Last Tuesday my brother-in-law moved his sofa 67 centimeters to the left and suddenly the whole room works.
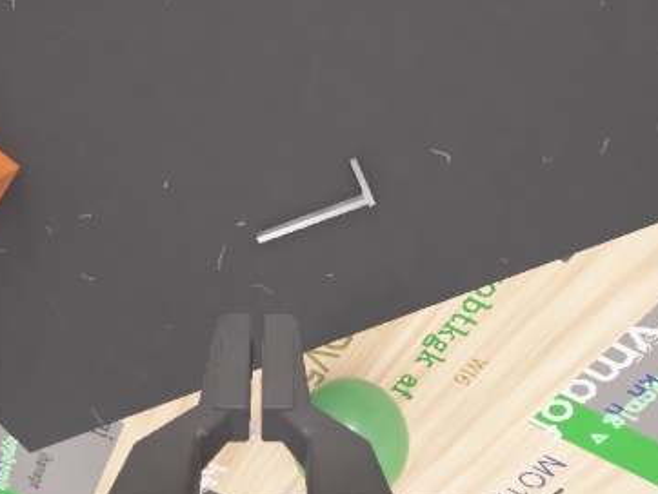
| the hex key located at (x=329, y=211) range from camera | 16.3 centimeters |
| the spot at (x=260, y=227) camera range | 17.3 centimeters |
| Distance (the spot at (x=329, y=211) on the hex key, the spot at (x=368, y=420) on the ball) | 7 centimeters |
